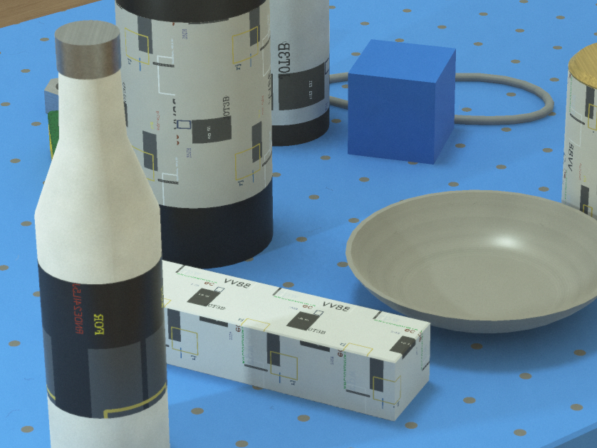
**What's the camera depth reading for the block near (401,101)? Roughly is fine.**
144 cm

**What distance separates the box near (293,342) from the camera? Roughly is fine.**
119 cm

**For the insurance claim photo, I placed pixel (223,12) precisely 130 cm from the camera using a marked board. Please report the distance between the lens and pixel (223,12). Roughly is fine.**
130 cm

